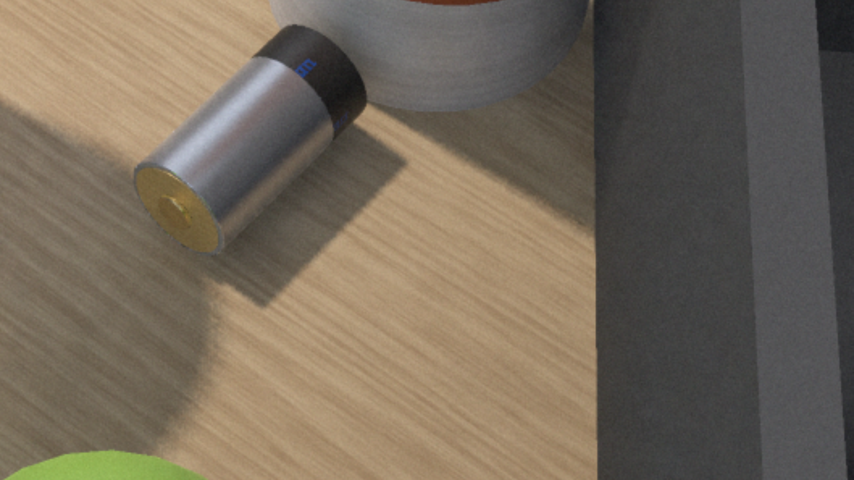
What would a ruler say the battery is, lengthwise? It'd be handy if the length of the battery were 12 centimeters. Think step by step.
Distance ≈ 63.1 cm
Opposite edges: (160, 225), (342, 52)
Span in pixels = √((342 − 160)² + (225 − 52)²) = 251 px
Focal length ≈ 2890 px
True span = distance × span in pixels / focal length = 63.1 × 251 / 2890 = 5.5 cm
